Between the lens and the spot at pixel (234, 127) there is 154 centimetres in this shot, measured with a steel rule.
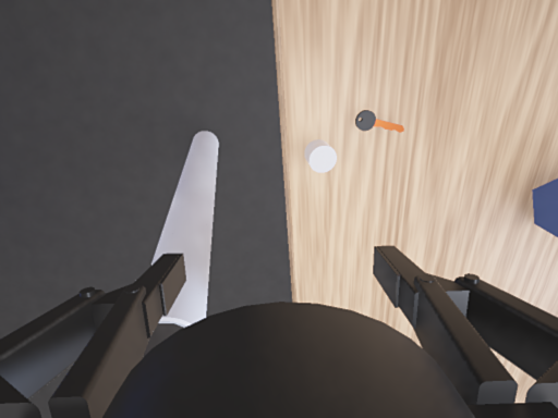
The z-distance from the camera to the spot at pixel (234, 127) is 154 centimetres.
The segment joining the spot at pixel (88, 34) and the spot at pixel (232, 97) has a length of 60 centimetres.
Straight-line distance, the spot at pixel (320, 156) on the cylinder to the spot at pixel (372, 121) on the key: 8 centimetres.
